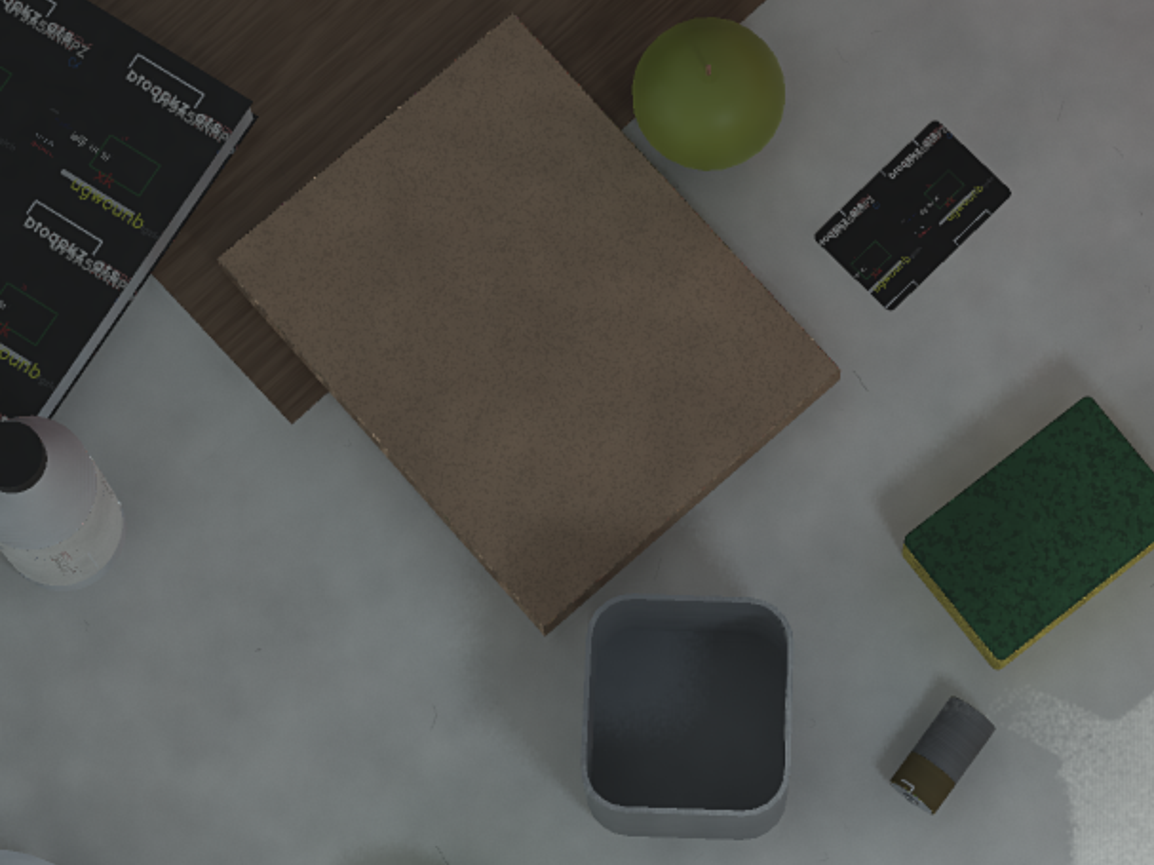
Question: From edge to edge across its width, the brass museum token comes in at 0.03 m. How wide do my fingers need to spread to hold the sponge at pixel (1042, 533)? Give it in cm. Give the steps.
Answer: Distance ≈ 203.8 cm
Opposite edges: (993, 469), (1093, 595)
Size in the image = √((1093 − 993)² + (595 − 469)²) = 161 px
Focal length ≈ 4330 px
True size = distance × size in the image ÷ focal length = 203.8 × 161 ÷ 4330 = 7.6 cm
